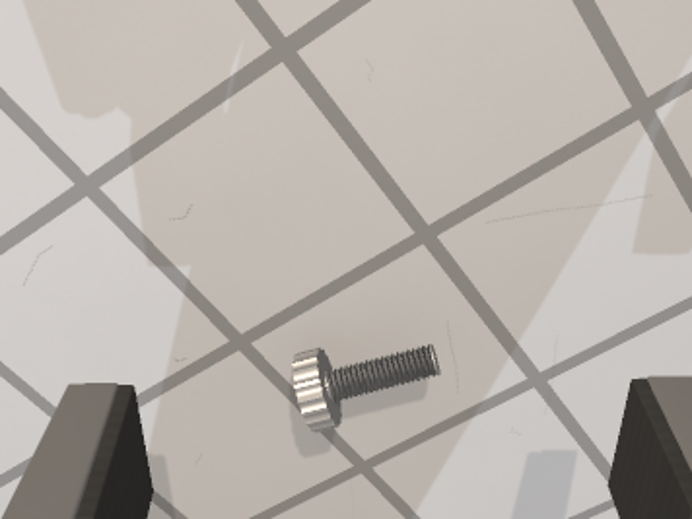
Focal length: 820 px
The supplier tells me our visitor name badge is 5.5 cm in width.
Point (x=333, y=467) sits 17.1 cm from the camera.
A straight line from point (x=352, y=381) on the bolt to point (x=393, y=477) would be 3.7 cm long.
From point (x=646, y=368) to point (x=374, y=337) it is 5.3 cm.
